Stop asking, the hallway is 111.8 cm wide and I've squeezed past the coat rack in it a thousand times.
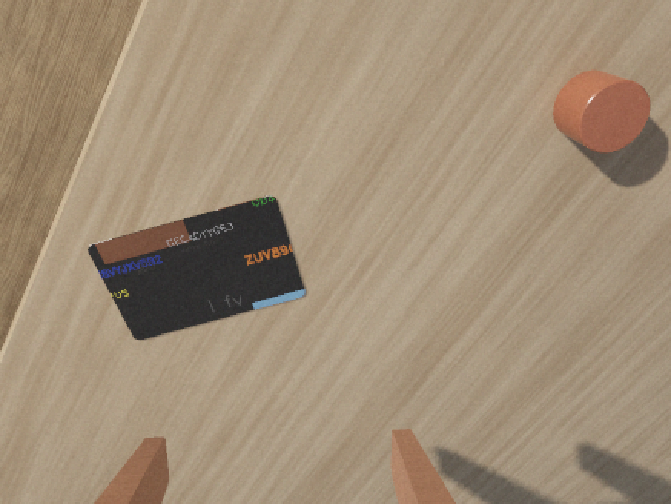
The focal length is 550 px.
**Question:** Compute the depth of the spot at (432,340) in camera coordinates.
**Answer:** 28.5 cm.

